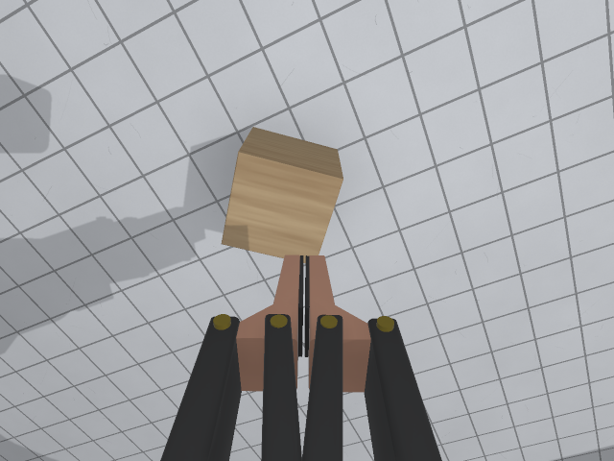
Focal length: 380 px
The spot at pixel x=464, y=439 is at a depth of 0.335 meters.
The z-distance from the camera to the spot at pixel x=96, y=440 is 0.343 meters.
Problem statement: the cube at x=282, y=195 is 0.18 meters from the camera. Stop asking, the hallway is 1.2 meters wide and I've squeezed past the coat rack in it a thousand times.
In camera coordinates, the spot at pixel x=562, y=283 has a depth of 0.261 meters.
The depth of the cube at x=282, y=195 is 0.18 meters.
